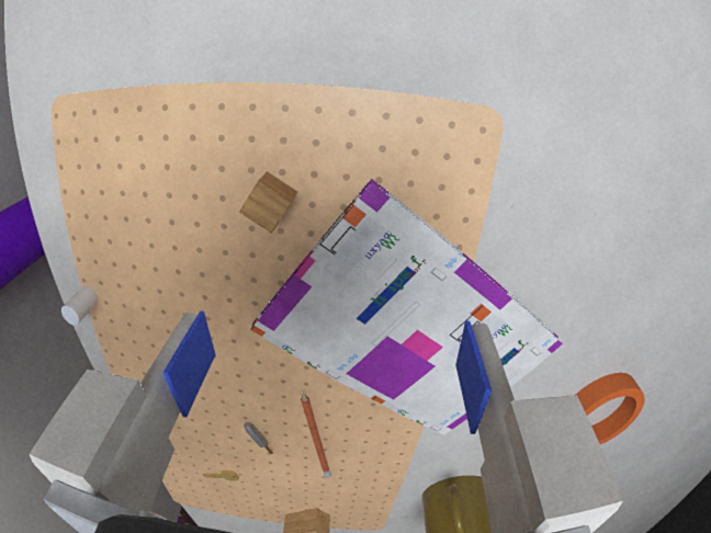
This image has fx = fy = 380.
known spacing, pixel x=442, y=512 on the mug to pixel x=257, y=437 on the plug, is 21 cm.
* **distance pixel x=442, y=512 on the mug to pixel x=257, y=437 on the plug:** 21 cm.
